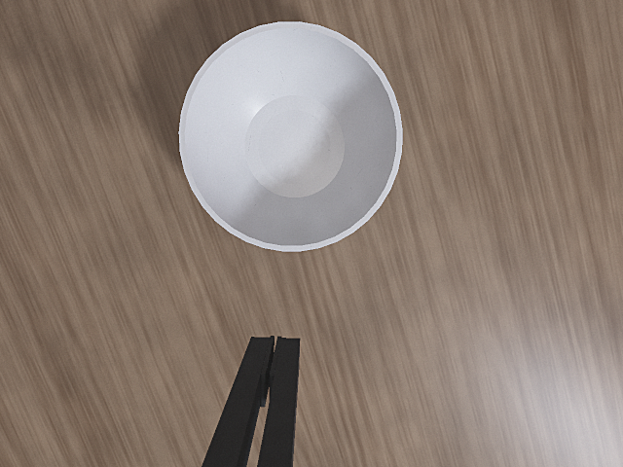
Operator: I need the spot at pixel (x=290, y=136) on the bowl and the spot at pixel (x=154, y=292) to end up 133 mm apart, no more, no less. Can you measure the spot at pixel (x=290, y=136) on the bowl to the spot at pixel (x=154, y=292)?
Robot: 134 mm
